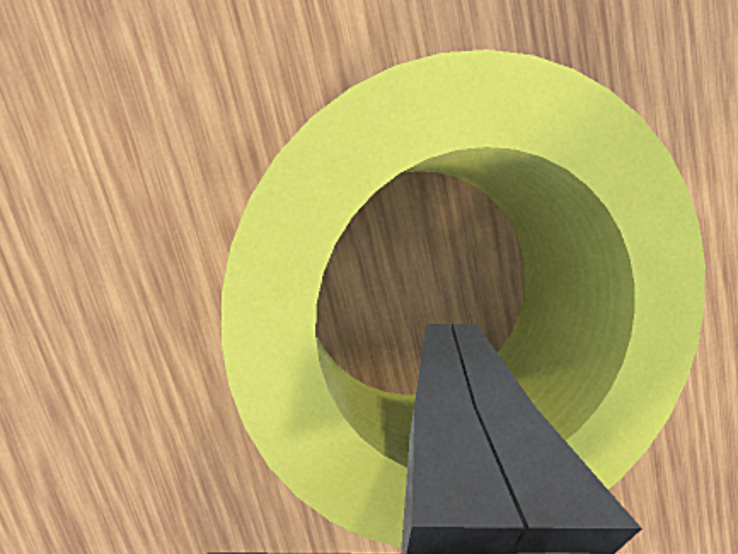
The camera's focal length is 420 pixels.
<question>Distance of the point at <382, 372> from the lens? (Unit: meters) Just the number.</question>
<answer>0.144</answer>
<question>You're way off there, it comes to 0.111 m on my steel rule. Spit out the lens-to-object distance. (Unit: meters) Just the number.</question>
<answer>0.111</answer>
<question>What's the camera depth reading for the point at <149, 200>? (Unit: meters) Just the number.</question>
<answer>0.095</answer>
